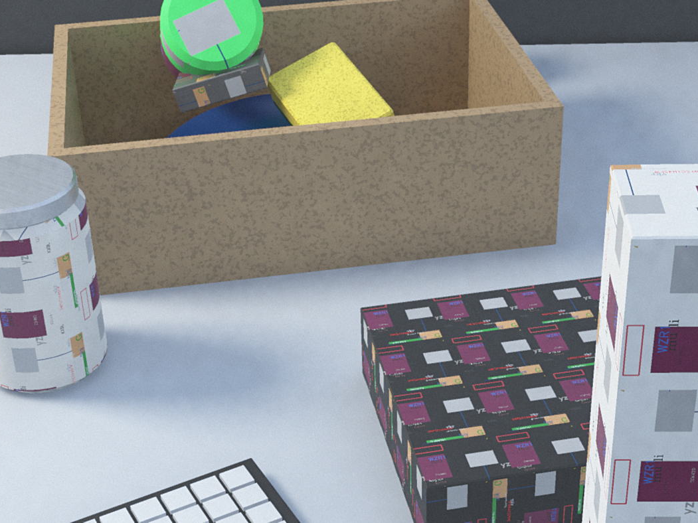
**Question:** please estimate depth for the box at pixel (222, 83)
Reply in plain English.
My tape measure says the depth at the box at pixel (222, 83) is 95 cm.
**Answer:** The box at pixel (222, 83) has a depth from the camera of 95 cm.

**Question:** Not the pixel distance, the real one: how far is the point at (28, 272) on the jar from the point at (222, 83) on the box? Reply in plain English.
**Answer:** The vector from the point at (28, 272) on the jar to the point at (222, 83) on the box has a length of 24.9 cm.

